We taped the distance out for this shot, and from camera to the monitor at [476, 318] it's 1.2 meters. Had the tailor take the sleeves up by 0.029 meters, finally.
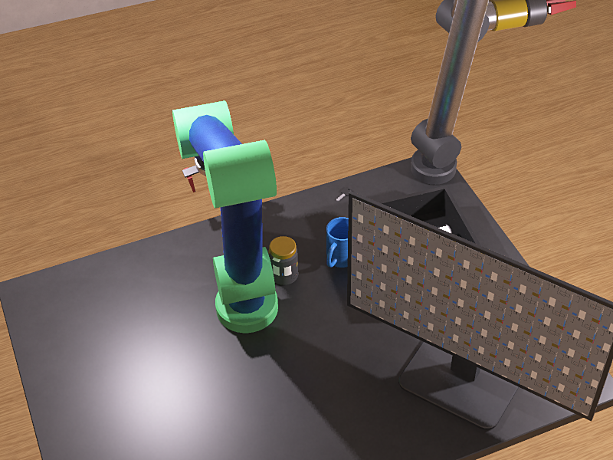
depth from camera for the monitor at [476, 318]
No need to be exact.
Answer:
Using the given value, 1.2 meters.
